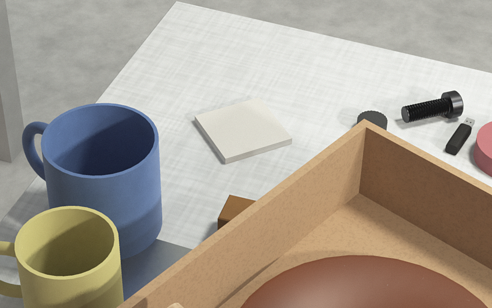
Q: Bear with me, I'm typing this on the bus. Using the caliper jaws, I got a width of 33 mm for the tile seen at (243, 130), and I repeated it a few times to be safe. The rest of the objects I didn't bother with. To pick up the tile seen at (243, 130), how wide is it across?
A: 33 mm.
